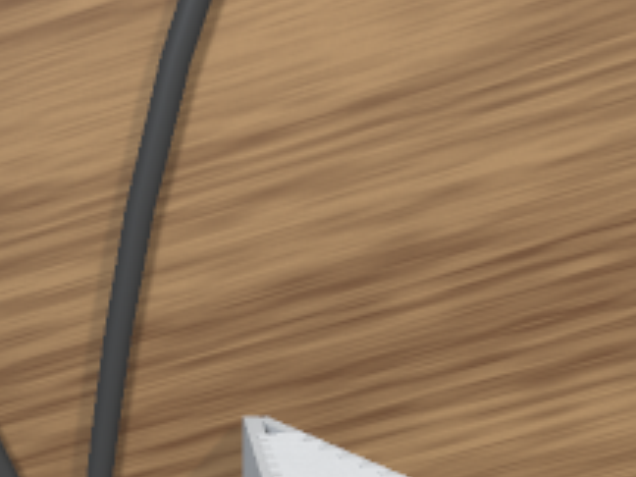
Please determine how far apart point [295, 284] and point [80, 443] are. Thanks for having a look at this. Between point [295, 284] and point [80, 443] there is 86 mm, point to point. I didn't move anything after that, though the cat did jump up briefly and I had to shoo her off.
86 mm
